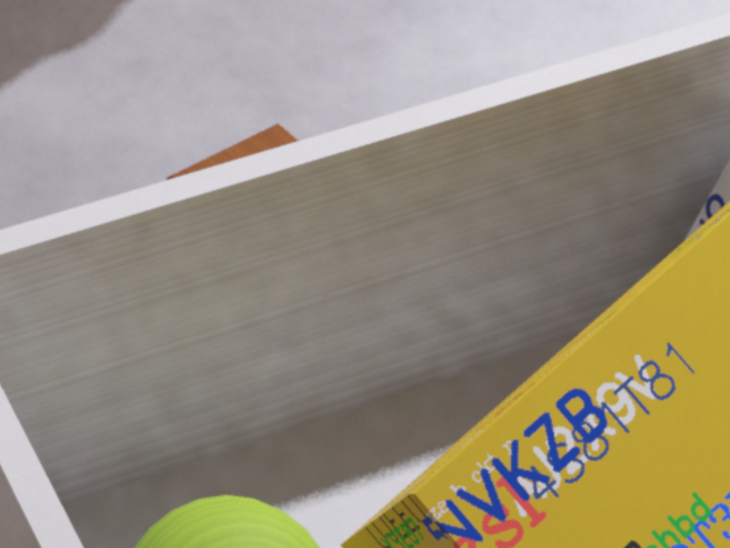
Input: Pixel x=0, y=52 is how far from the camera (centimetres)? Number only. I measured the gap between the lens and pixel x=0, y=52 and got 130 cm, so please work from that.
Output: 130
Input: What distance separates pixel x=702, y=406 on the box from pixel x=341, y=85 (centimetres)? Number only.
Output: 42.1
